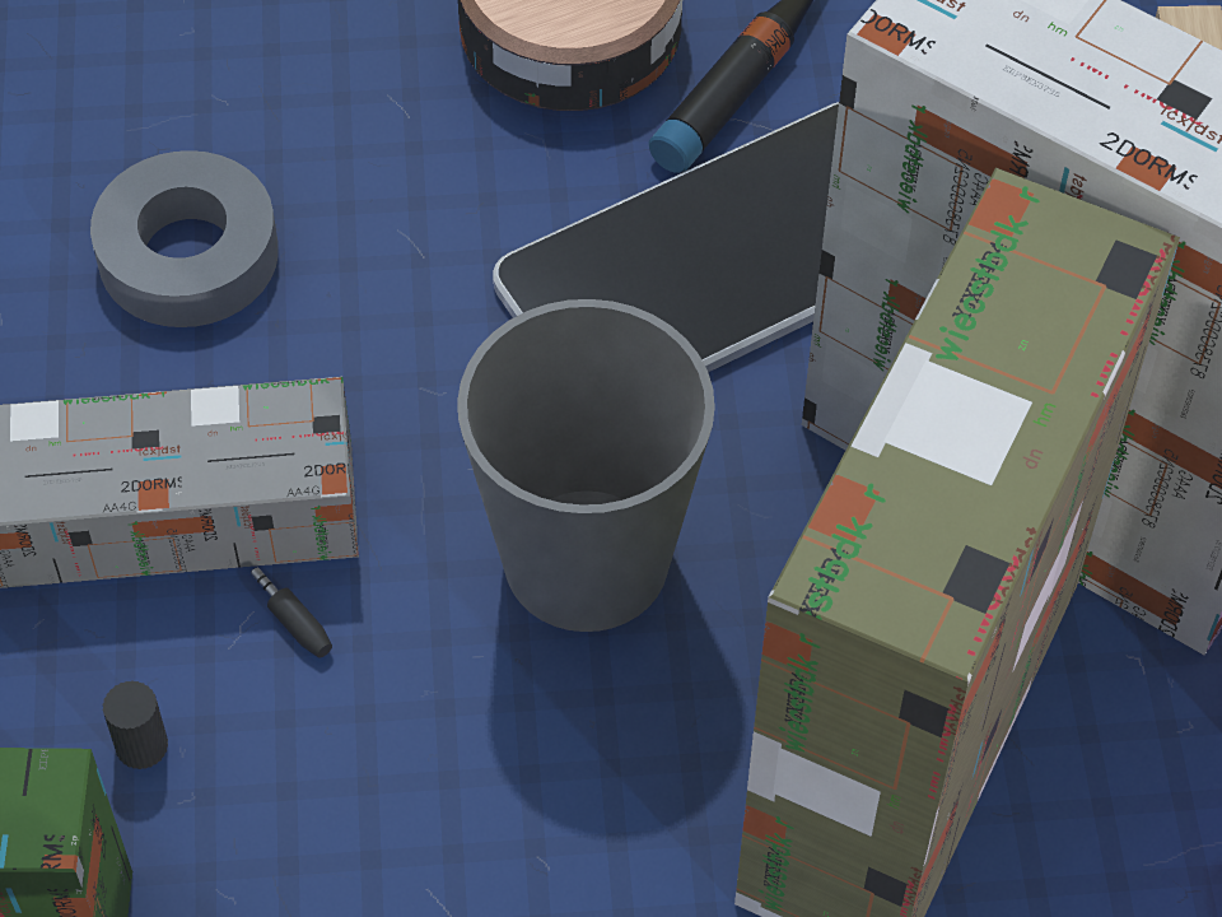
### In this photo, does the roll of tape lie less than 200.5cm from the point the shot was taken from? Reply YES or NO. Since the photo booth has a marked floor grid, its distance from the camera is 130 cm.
YES

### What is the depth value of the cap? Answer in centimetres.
115.9

